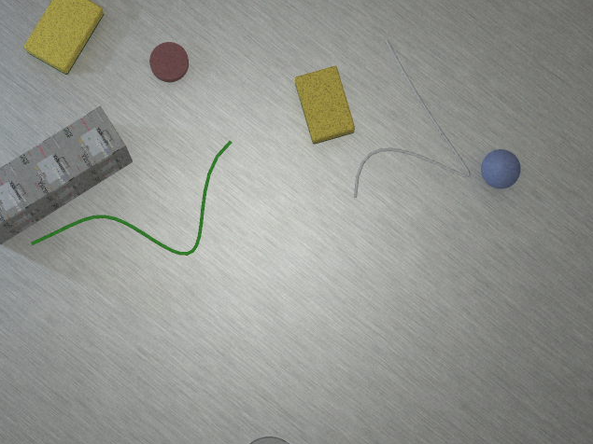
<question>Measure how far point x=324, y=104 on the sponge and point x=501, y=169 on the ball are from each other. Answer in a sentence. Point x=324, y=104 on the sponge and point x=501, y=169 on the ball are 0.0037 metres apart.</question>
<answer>That 0.0037 metres doesn't fit this picture. I'd estimate 0.27 metres.</answer>
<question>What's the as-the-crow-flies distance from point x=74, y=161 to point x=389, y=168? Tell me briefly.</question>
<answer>roughly 0.46 metres</answer>
